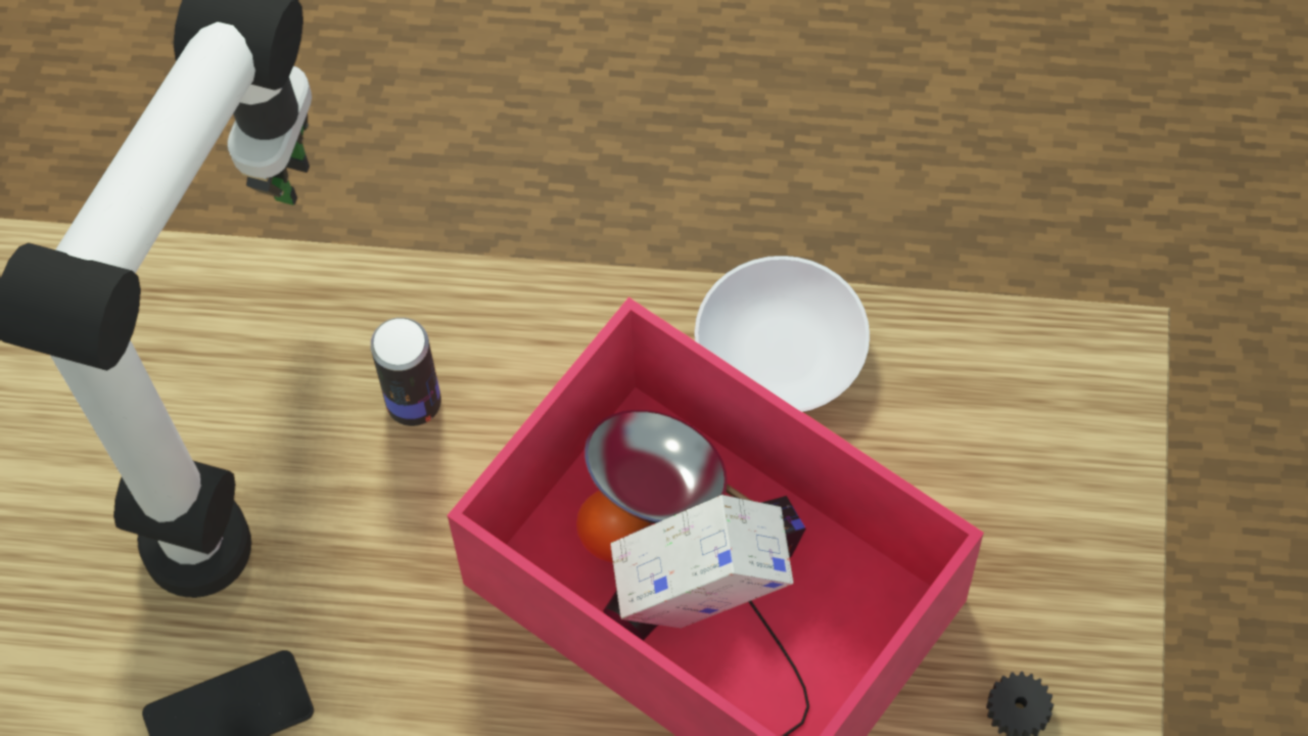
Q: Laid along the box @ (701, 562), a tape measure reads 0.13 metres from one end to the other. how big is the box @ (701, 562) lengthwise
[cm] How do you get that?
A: Actual size ≈ 13.0 cm, as given
No estimate is needed, so the answer is 13.0 cm.
